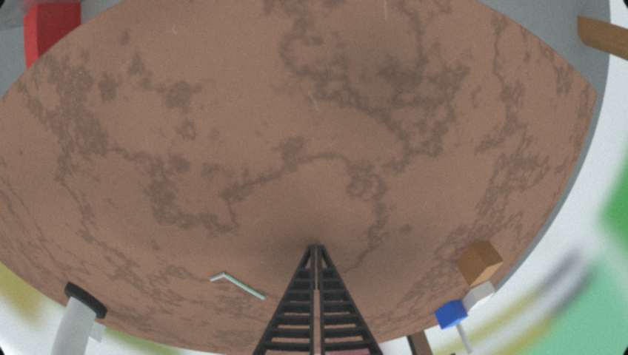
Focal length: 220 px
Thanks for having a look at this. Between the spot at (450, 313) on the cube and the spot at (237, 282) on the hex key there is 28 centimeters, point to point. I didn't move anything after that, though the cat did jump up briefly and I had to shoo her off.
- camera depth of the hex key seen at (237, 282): 13.8 centimeters.
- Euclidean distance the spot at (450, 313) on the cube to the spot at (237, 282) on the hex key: 28 centimeters.
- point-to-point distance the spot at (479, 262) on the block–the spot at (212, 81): 22.1 centimeters.
